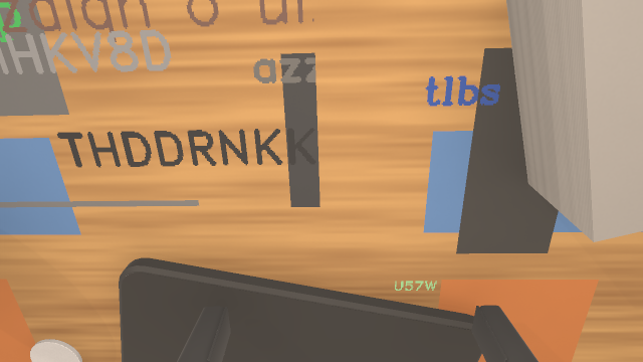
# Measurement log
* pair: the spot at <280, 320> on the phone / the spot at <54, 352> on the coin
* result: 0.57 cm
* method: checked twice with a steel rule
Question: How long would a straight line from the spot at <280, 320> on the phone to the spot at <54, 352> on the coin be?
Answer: Roughly 10.9 cm. The 0.57 cm figure must have the wrong number or unit.

